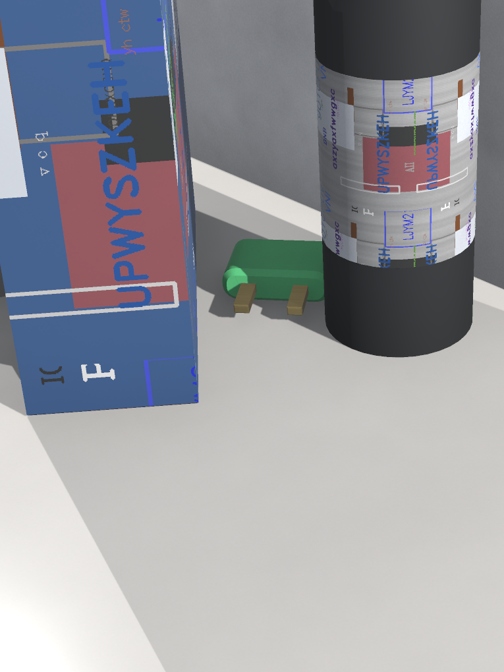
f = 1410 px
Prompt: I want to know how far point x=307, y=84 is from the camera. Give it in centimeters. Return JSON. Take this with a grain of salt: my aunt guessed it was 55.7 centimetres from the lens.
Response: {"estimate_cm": 63.2}

